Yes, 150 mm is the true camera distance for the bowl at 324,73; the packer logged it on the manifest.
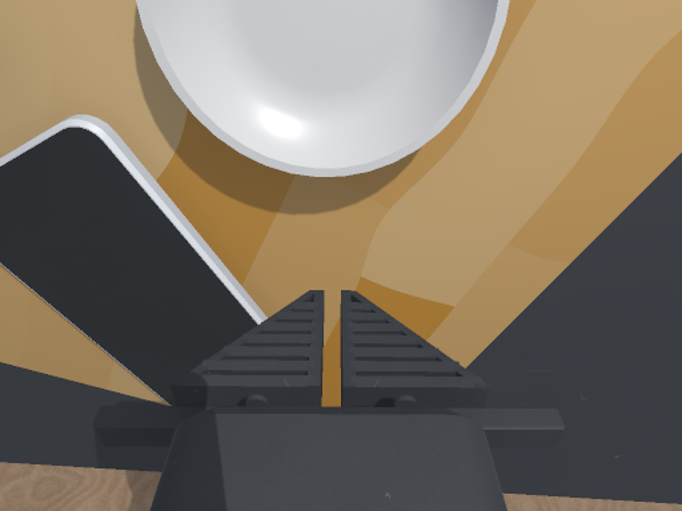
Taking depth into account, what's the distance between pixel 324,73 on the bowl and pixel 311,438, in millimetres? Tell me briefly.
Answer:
118 mm
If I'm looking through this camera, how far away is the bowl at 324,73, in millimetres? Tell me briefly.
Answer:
Depth: 150 mm.
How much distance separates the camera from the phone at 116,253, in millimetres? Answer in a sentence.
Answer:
It's 187 mm away.
